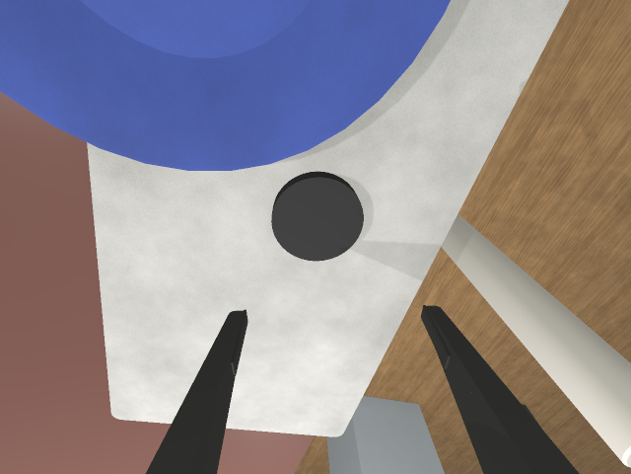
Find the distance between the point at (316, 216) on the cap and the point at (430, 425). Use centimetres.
Going straight from the point at (316, 216) on the cap to the point at (430, 425) covers 206.8 centimetres.
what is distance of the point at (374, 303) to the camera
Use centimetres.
The distance between the lens and the point at (374, 303) is 23.5 centimetres.
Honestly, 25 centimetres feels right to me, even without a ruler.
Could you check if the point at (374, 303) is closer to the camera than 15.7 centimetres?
No.
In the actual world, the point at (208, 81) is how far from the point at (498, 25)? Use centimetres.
As the crow flies, the point at (208, 81) to the point at (498, 25) is 14.8 centimetres.
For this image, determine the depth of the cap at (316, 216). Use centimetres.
The cap at (316, 216) is at a depth of 18.3 centimetres.
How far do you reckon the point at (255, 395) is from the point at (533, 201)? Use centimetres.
Straight-line distance, the point at (255, 395) to the point at (533, 201): 123 centimetres.
